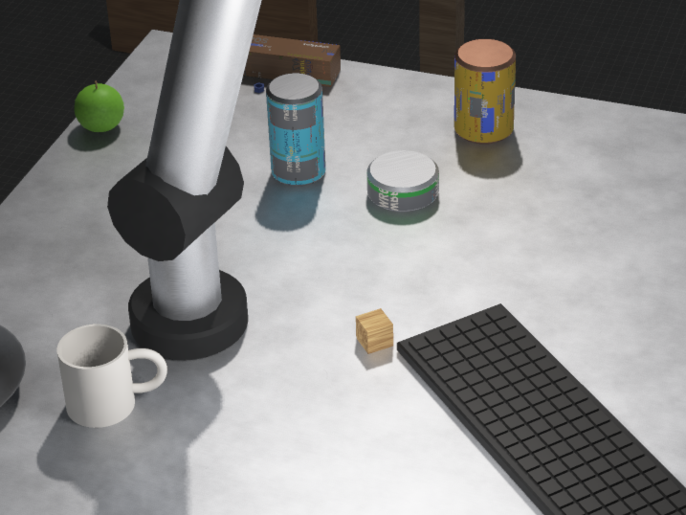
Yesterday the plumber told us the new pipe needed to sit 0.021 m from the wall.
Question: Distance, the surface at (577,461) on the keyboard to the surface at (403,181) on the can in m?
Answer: 0.48 meters

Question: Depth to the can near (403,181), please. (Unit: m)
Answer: 2.09 meters

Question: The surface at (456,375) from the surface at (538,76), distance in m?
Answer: 2.38 meters

